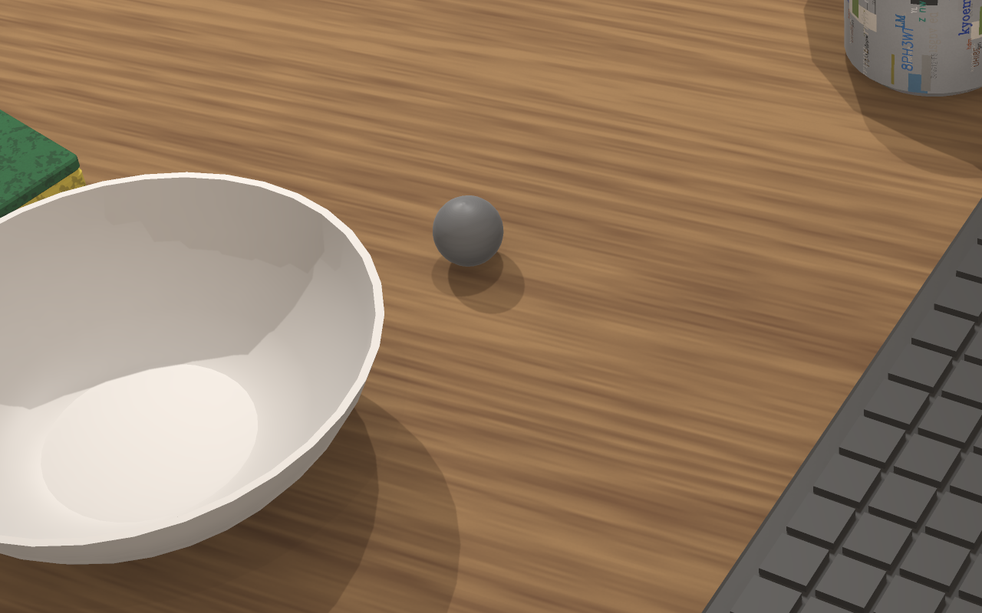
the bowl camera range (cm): 75
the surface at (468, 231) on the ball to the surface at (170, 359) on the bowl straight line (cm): 12
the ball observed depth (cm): 76
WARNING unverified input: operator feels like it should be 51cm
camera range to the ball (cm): 76
